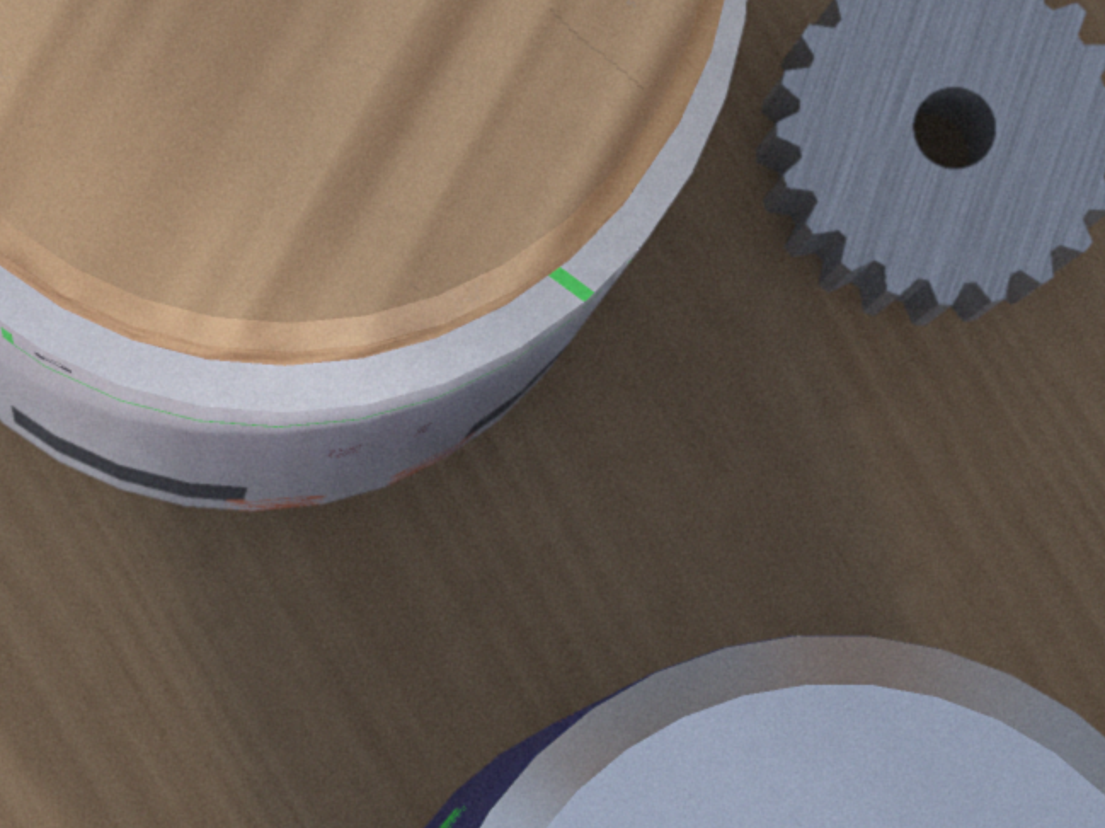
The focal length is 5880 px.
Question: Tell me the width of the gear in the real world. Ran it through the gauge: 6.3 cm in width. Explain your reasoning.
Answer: Actual size ≈ 6.3 cm (given)
Answer: 6.3 cm
